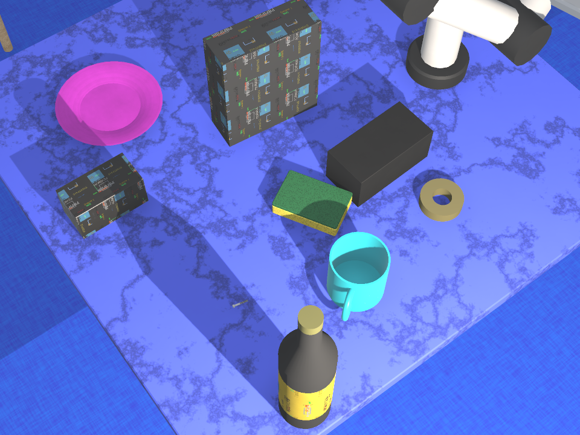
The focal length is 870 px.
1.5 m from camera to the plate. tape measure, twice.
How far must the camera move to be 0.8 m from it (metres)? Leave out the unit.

0.7

